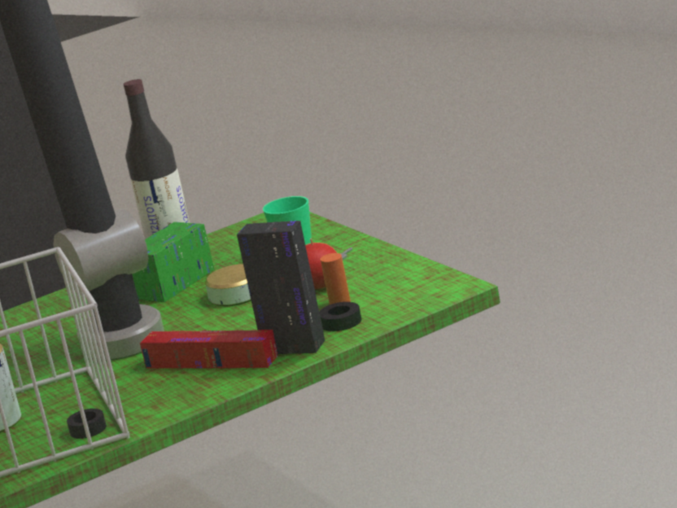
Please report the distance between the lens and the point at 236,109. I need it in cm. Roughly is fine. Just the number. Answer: 603
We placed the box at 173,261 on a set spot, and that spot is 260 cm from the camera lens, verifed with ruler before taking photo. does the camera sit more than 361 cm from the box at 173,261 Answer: Nope.
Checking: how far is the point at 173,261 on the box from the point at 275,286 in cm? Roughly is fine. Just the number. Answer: 33
